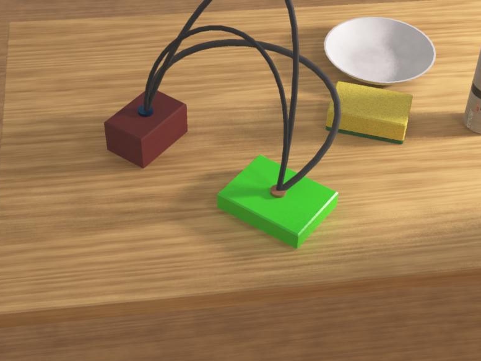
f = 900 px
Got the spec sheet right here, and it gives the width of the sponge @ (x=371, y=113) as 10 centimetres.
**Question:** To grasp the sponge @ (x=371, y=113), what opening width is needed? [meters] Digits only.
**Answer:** 0.1

